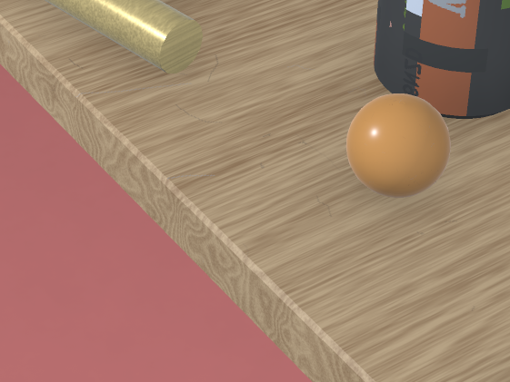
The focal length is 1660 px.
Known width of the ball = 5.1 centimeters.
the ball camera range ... 80.5 centimeters.
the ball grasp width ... 5.1 centimeters.
